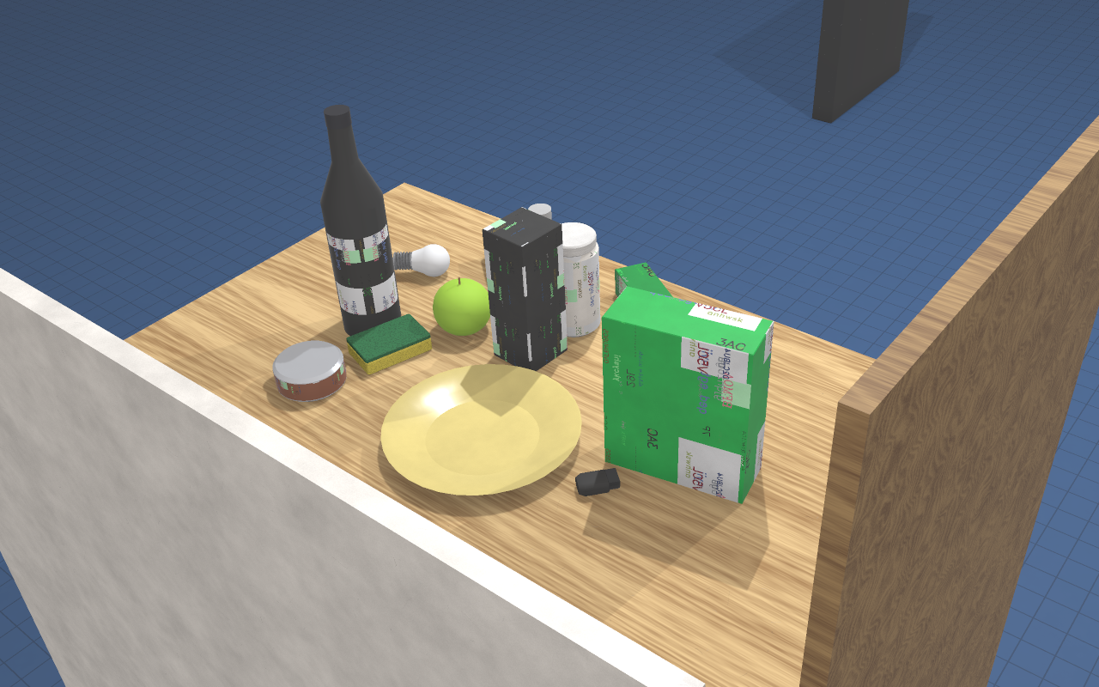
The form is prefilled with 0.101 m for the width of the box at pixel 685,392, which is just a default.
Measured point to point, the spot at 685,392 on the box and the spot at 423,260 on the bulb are 0.535 m apart.
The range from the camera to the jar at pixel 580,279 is 1.365 m.
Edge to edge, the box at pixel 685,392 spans 0.169 m.
